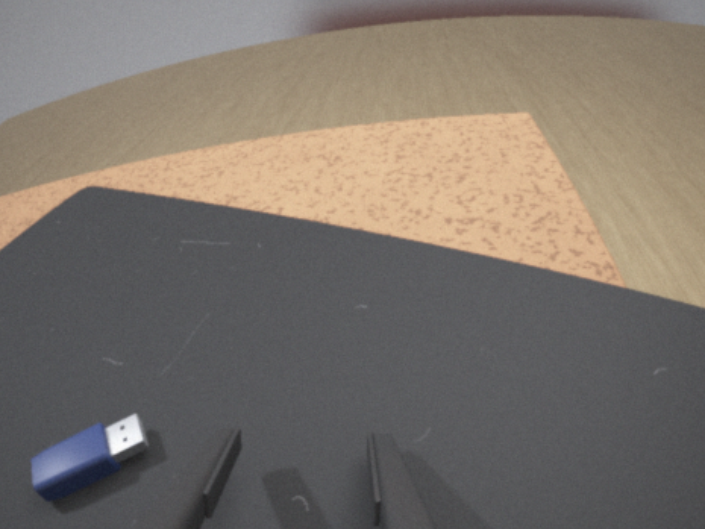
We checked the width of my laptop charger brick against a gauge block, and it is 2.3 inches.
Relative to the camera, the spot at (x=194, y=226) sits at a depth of 9.7 inches.
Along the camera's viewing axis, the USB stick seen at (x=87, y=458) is 5 inches out.
